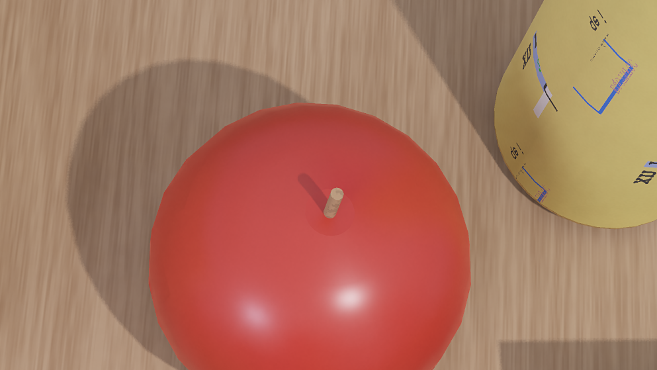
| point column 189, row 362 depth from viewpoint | 36.4 cm |
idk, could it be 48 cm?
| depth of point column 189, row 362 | 36.4 cm |
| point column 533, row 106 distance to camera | 39.4 cm |
